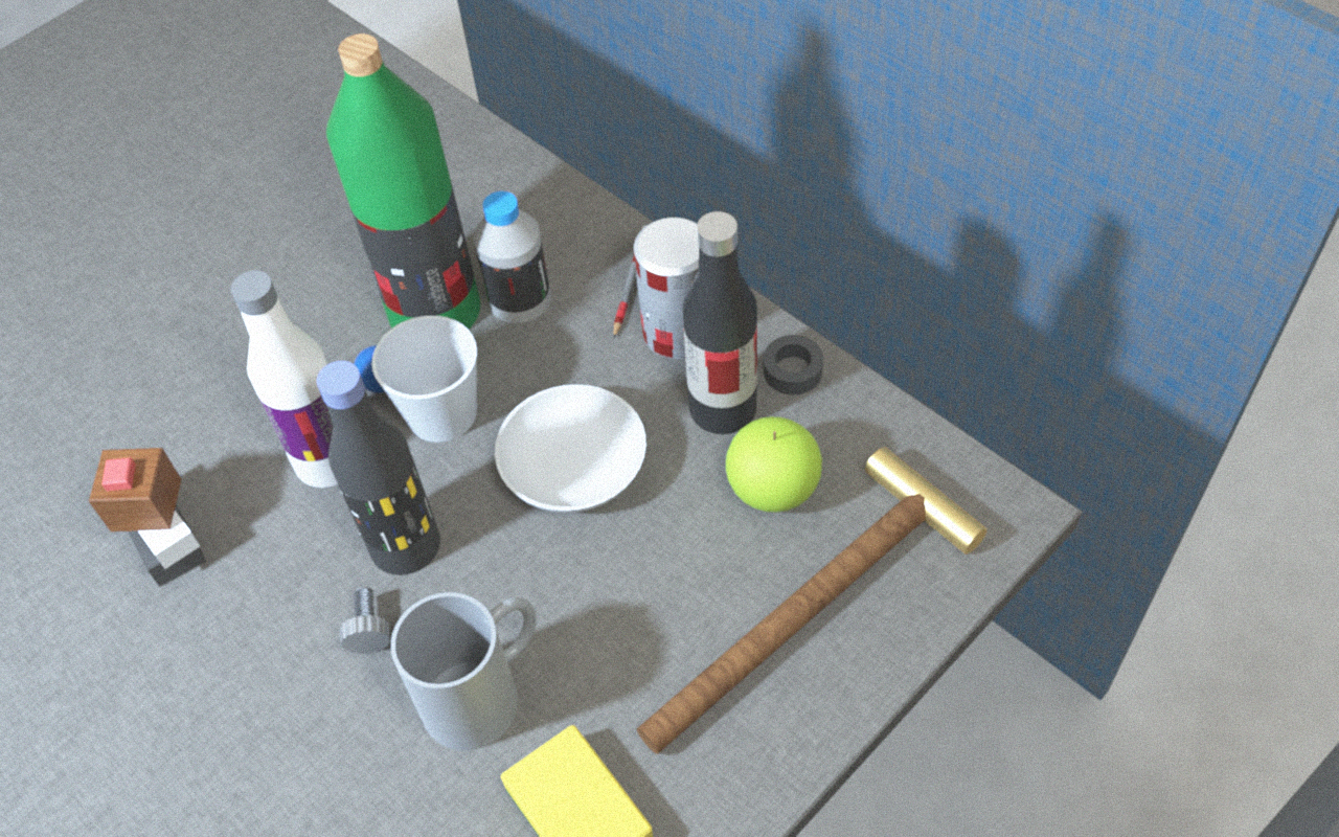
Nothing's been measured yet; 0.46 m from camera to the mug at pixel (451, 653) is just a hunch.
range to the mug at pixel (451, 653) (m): 1.089
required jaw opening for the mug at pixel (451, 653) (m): 0.083
